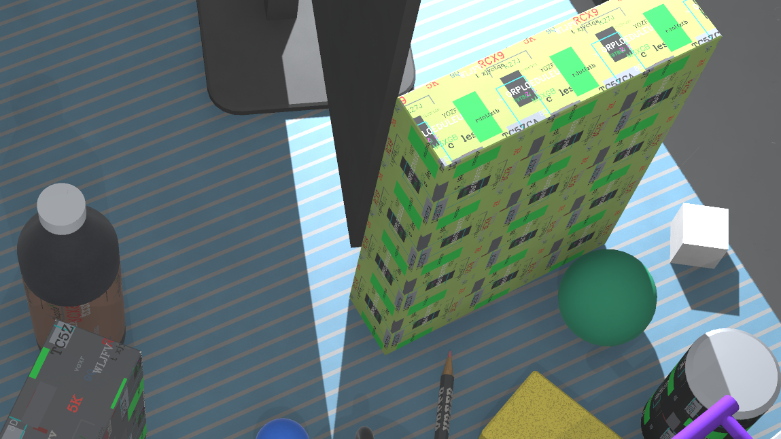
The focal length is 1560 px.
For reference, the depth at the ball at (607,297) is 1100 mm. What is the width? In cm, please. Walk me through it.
Depth = 110.0 cm (from the question)
Opposite edges: (558, 297), (656, 297)
Size in the image = 656 - 558 = 98 px
Actual size = depth · size in the image / focal length = 110.0 · 98 / 1560 = 6.9 cm
